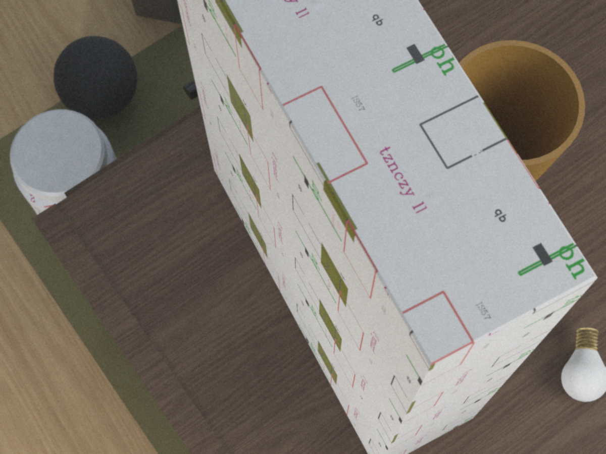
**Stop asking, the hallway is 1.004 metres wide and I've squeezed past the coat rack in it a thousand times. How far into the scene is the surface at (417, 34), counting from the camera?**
0.356 metres.

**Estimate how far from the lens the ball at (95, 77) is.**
0.819 metres.

